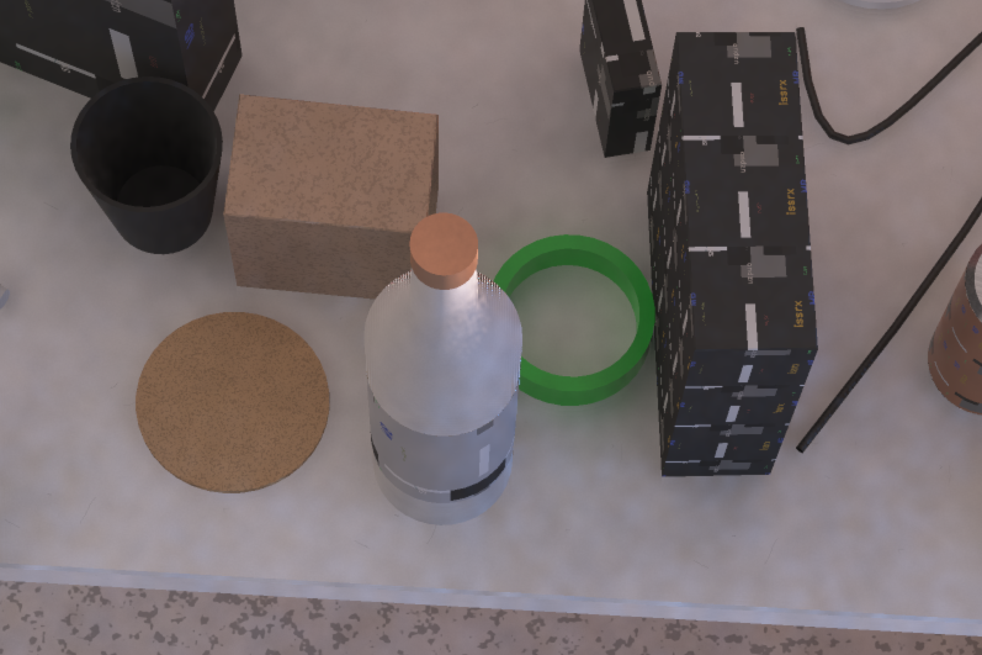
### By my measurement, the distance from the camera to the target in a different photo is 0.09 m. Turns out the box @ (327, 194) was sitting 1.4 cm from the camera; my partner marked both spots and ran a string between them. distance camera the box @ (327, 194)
Roughly 1.38 m. The 1.4 cm figure must have the wrong number or unit.

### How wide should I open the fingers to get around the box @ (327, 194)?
0.11 m

